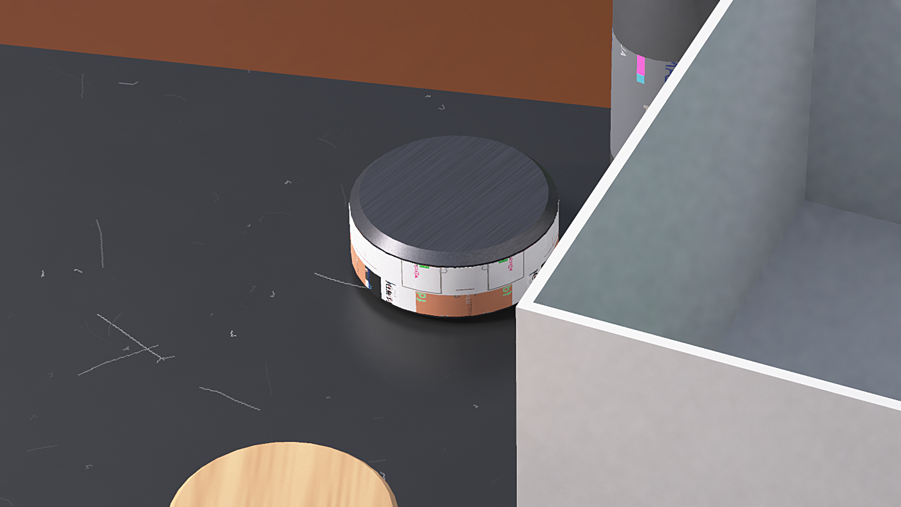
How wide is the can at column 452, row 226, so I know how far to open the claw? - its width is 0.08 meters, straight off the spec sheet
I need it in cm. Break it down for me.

True size = 8.0 cm (as stated)
So the width is 8.0 cm.
